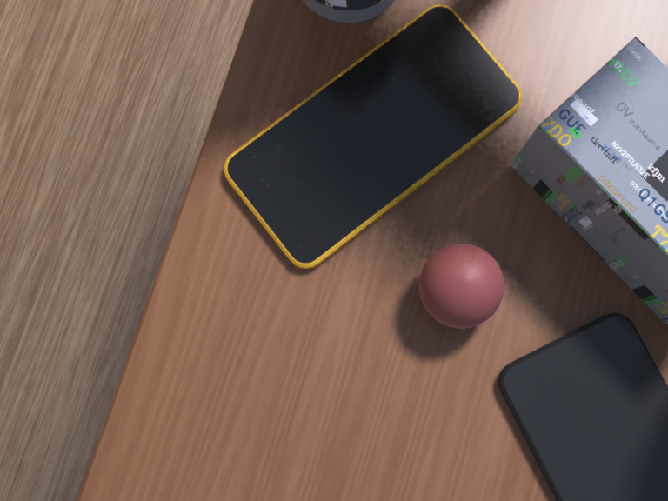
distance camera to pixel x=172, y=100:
111.6 cm
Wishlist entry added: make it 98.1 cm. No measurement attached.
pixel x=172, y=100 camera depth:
111.6 cm
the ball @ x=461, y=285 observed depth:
38 cm
